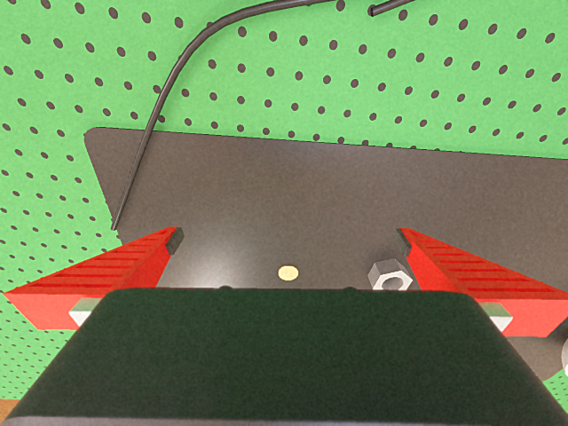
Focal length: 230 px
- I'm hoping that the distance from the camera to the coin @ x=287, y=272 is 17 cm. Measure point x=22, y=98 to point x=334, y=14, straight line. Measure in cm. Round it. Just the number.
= 21
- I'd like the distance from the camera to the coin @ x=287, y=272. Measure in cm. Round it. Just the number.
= 23
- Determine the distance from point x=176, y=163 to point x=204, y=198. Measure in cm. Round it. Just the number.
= 3
